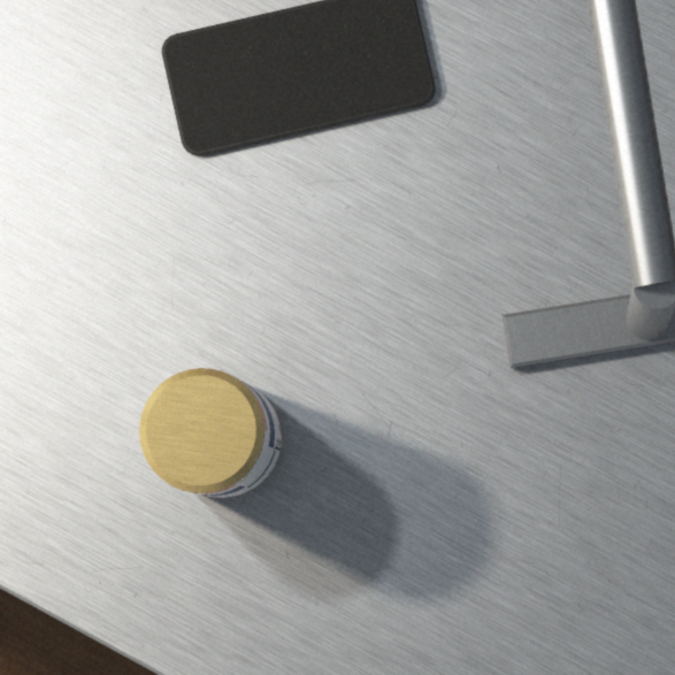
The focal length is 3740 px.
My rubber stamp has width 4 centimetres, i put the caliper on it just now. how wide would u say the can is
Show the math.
Distance from the camera ≈ 196.5 cm
Opposite edges: (195, 492), (225, 373)
Size in pixels = √((225 − 195)² + (492 − 373)²) = 123 px
Real size = distance from the camera × size in pixels ÷ focal length = 196.5 × 123 ÷ 3740 = 6.5 cm
